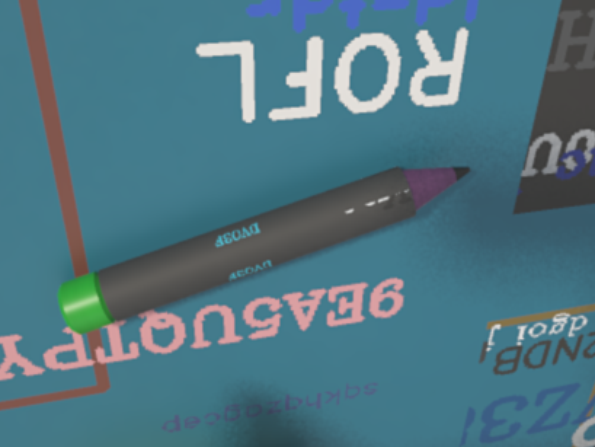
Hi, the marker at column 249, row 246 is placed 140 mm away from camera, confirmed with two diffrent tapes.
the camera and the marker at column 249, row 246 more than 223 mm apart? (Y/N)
N
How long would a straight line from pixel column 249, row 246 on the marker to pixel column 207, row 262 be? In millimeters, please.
approximately 8 mm
